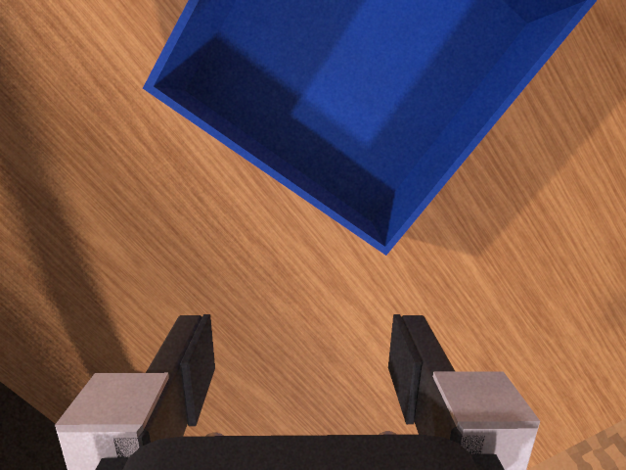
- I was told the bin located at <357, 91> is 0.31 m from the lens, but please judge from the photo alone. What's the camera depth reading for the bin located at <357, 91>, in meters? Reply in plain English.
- Roughly 0.27 m from the viewpoint.
